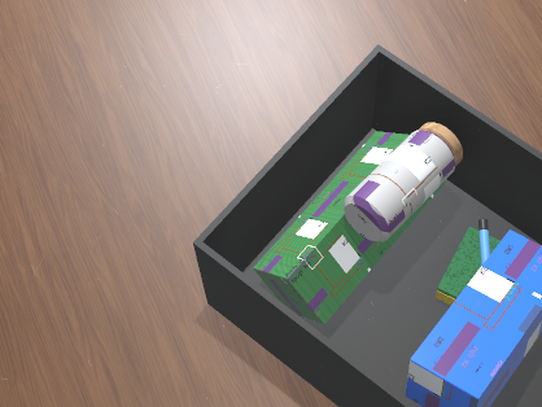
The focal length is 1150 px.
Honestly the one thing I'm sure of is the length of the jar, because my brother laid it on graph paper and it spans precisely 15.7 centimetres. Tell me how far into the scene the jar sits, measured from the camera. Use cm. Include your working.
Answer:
Real size ≈ 15.7 cm, as given
Edge pixels: (354, 230), (452, 133)
Size in the image = sqrt((452 - 354)^2 + (230 - 133)^2) = 138 px
Distance from the camera = focal length * real size / size in the image = 1150 * 15.7 / 138 = 130.8 cm
